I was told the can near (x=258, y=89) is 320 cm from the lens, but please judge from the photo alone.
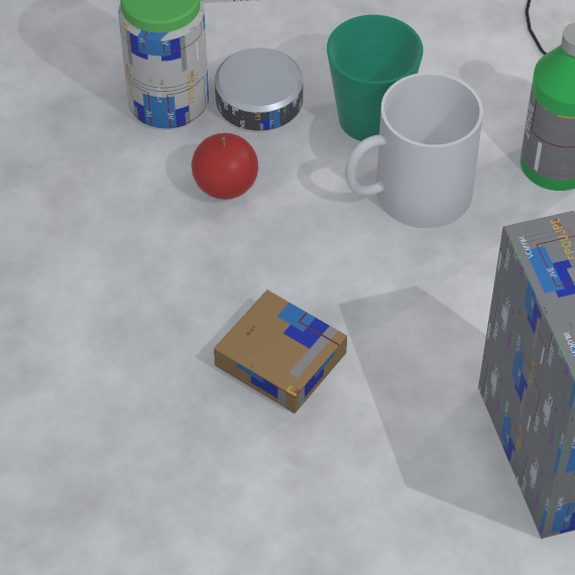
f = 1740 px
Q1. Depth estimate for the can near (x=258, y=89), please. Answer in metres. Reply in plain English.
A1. 1.65 m from the camera.

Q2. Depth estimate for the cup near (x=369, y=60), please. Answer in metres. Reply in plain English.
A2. About 1.66 m from the camera.

